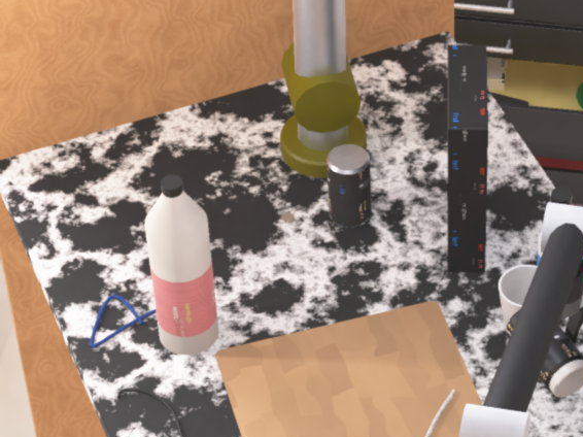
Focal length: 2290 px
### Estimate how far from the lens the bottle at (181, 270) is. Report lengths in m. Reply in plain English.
Roughly 3.23 m from the viewpoint.

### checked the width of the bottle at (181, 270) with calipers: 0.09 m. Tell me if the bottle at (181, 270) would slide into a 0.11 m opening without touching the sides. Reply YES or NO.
YES

